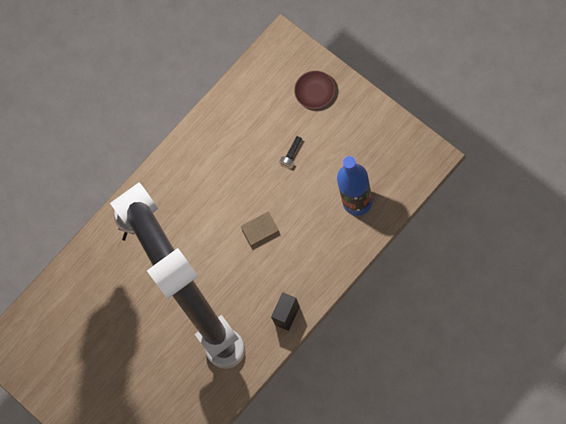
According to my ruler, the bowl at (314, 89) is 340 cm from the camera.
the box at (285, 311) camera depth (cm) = 317
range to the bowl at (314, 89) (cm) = 340
